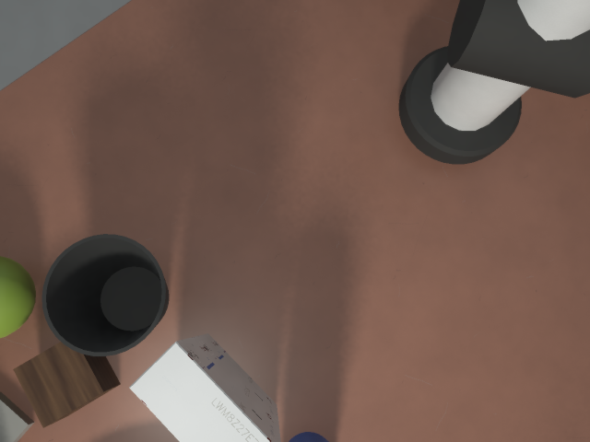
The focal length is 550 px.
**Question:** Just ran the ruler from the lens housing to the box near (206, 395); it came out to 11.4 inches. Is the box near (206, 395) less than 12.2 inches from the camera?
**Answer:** yes

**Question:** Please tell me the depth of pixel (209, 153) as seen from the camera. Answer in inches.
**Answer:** 19 inches

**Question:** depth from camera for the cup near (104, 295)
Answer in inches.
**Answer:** 17.8 inches

